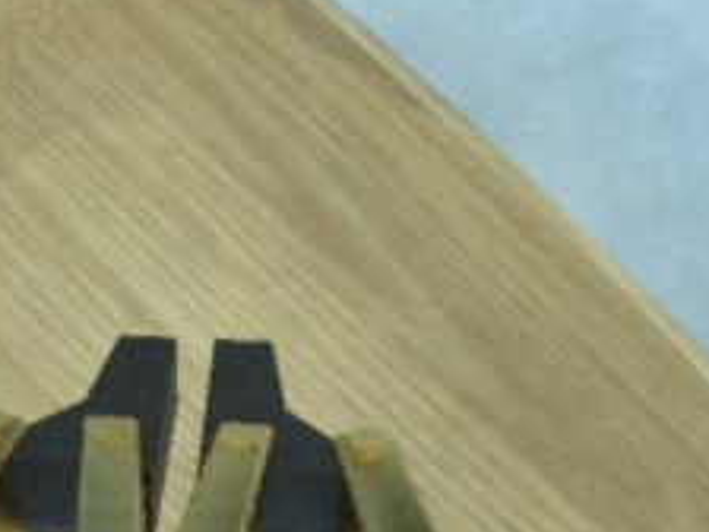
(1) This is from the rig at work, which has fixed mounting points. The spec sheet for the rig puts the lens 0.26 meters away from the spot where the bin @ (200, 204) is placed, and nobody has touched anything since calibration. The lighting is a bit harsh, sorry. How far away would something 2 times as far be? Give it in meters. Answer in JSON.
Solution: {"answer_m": 0.52}
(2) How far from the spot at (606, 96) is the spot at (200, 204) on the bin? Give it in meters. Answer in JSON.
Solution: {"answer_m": 0.126}
